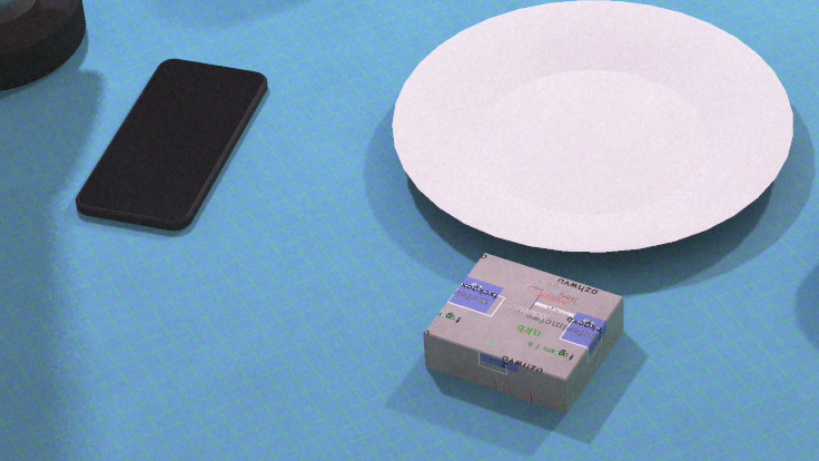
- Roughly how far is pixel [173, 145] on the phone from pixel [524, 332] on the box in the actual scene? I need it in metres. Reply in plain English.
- Just about 0.29 meters.
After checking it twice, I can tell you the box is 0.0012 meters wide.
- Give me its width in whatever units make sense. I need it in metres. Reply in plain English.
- Roughly 0.09 meters. The 0.0012 meters figure must have the wrong number or unit.
